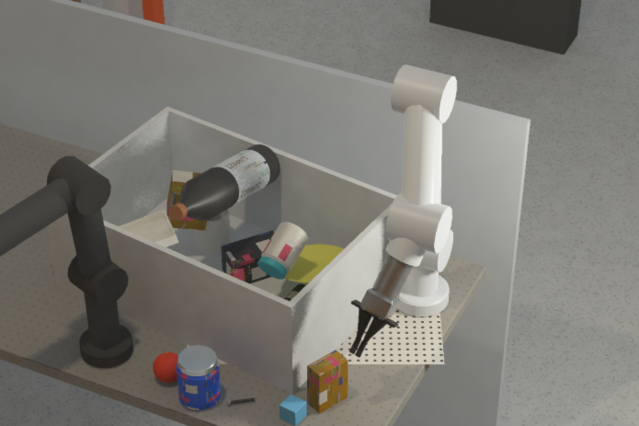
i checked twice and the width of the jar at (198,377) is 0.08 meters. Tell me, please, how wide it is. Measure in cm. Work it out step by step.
Physical size ≈ 8.0 cm, as given
There's nothing to calculate: the width is 8.0 cm.
